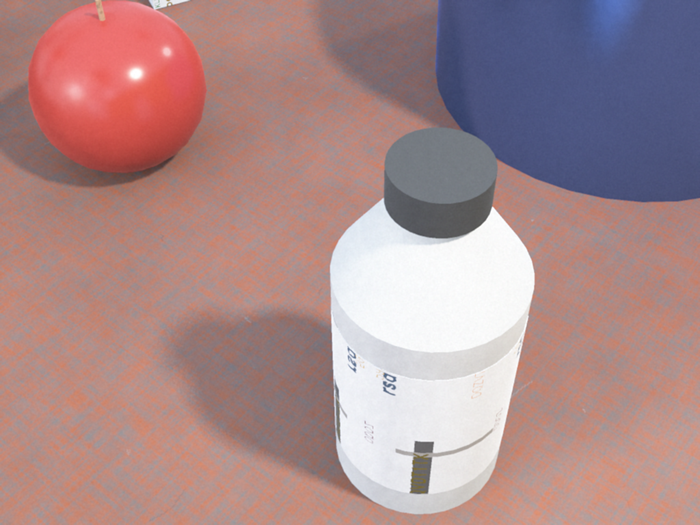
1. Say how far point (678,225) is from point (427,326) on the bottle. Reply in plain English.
Measured in 3D, the distance from point (427,326) on the bottle to point (678,225) is 21.4 centimeters.
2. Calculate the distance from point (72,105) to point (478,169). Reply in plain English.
In the real scene, point (72,105) and point (478,169) are separated by 22.2 centimeters, point to point.
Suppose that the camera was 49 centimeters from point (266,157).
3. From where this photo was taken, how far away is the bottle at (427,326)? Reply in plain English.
The bottle at (427,326) is at a depth of 27.5 centimeters.
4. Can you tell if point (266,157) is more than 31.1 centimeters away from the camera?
Yes.
